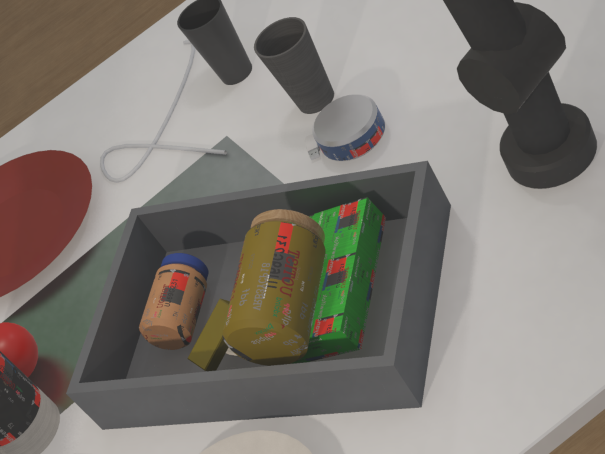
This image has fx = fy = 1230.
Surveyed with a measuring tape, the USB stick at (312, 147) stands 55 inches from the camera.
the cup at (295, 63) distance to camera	55 inches
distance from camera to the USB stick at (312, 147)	55 inches
